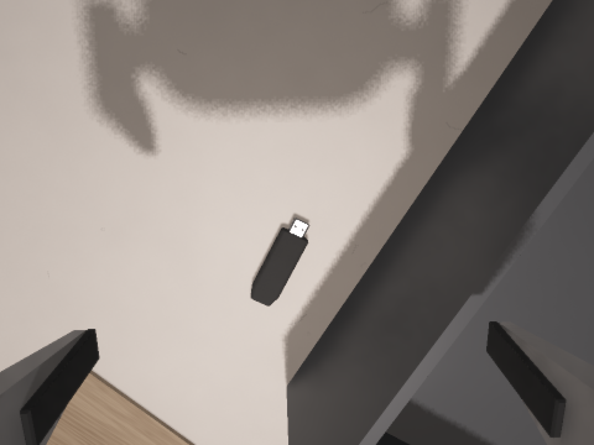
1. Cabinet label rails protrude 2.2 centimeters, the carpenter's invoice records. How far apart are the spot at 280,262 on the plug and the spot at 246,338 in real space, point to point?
4.6 centimeters
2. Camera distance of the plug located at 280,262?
22.6 centimeters
